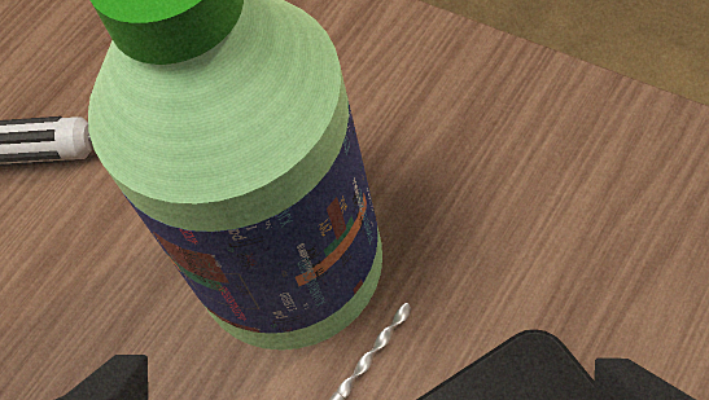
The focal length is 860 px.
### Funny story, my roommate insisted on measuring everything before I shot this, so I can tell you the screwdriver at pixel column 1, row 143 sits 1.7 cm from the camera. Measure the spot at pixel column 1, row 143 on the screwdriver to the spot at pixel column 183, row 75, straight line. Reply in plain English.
Roughly 16.4 cm.

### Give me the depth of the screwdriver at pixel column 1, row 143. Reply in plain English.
1.7 cm can't be right. It looks like about 31.2 cm.

